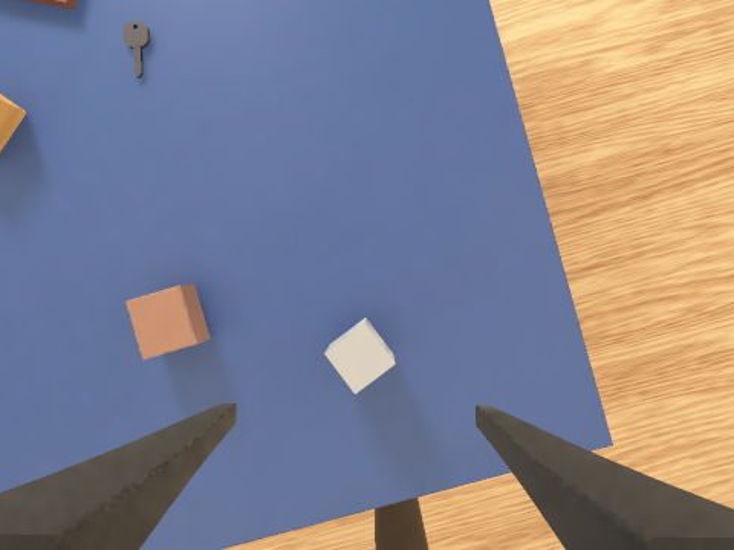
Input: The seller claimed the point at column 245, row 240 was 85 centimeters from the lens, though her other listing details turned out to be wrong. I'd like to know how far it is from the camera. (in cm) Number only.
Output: 31.1
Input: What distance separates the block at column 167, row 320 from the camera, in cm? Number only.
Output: 28.5
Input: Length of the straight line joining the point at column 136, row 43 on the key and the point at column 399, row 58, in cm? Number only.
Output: 20.8
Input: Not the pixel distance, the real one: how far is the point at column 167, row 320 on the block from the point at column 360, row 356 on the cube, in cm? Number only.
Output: 14.3
